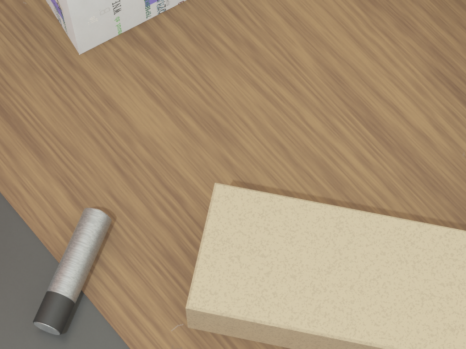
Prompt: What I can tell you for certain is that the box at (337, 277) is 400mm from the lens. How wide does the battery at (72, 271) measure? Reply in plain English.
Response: 10mm

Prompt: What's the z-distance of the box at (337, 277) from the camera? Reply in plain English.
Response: That's 400mm.

